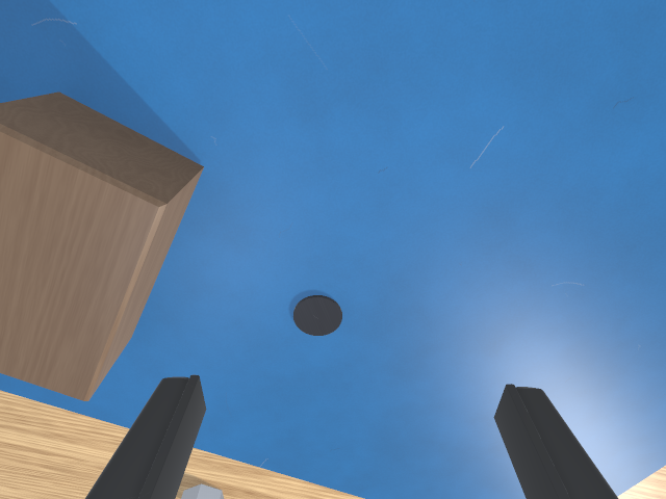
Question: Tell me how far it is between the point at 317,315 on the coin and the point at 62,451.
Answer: Somewhere around 19.3cm.

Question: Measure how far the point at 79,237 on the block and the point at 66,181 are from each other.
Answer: Around 1.8cm.

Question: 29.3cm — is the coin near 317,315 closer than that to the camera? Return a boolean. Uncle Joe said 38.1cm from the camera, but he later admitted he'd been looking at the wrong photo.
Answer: true

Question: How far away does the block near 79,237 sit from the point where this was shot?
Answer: That's 12cm.

